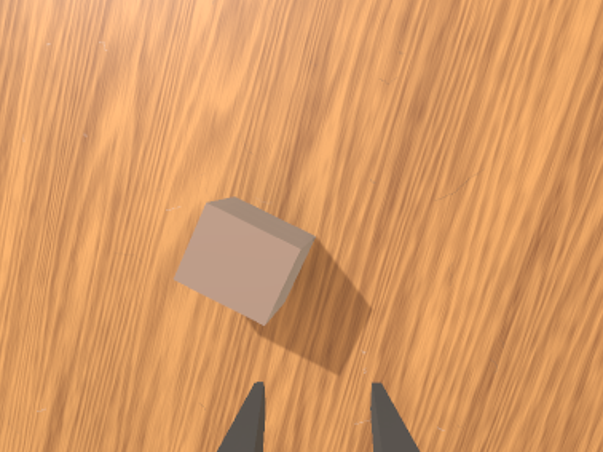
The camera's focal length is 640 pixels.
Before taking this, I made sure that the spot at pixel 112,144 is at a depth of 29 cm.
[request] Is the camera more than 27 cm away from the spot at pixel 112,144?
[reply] yes
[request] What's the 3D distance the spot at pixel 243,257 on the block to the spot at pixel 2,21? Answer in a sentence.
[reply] I get 16 cm.
